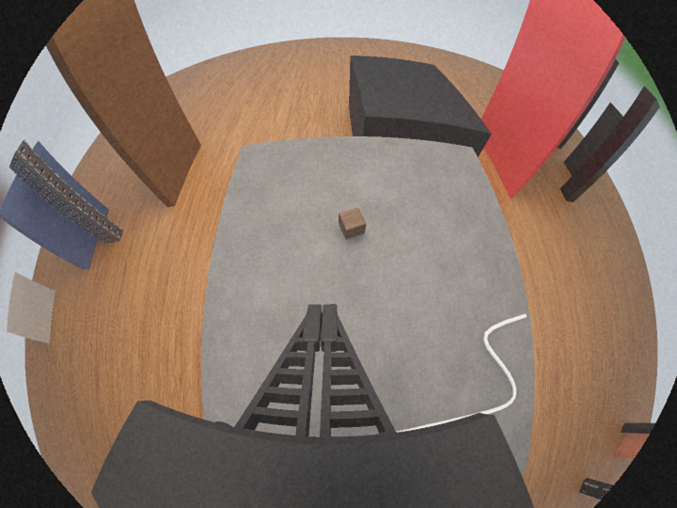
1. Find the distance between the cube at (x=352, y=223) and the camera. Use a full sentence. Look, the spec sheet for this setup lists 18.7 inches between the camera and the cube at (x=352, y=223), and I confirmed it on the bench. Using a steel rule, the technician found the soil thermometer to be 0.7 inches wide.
The scene depth at the cube at (x=352, y=223) is 18.7 inches.
